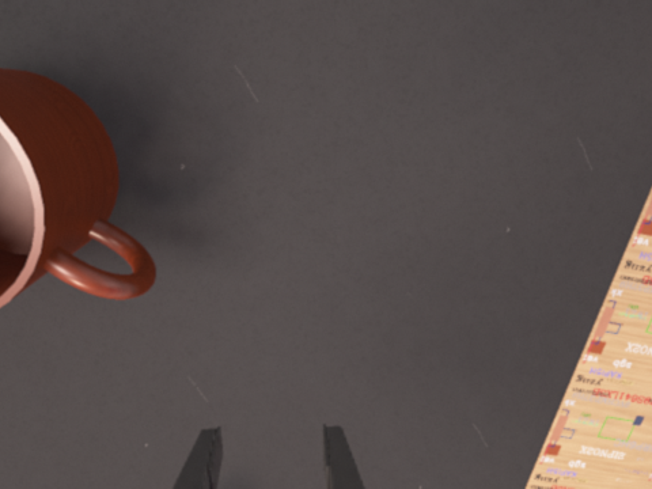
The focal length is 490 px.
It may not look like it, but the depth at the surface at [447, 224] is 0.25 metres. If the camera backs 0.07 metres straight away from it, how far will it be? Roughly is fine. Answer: 0.32 metres
